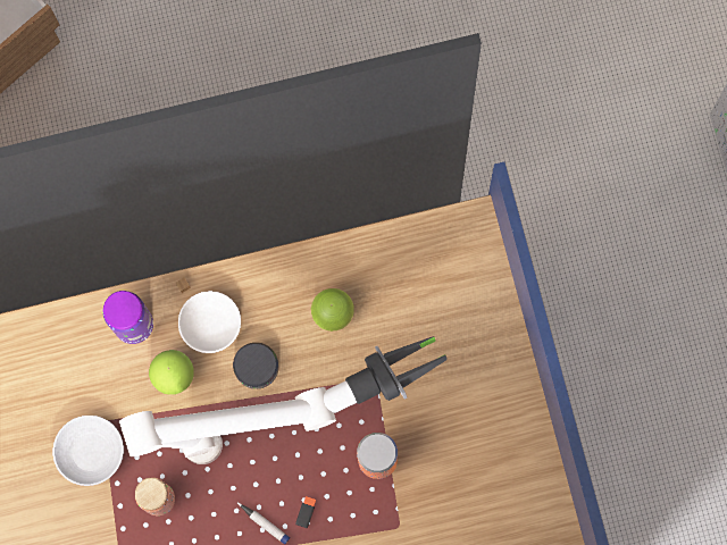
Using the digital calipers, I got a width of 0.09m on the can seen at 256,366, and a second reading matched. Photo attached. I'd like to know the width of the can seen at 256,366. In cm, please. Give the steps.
Actual size ≈ 9.0 cm (your figure)
There's nothing to calculate: the width is 9.0 cm.
